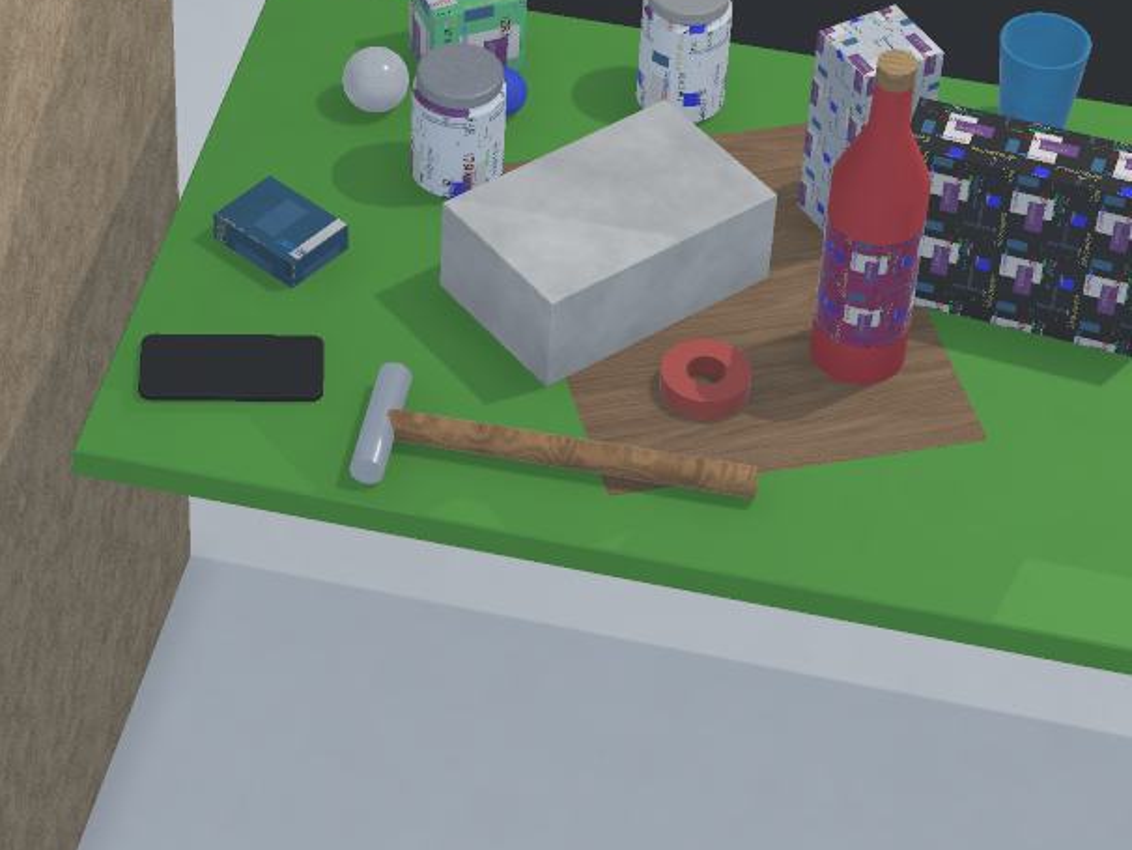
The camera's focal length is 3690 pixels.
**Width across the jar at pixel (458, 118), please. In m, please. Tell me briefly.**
0.08 metres or so.

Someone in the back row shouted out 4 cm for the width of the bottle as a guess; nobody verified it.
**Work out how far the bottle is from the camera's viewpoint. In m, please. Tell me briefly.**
Approximately 2.84 metres.

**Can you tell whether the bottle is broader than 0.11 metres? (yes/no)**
no

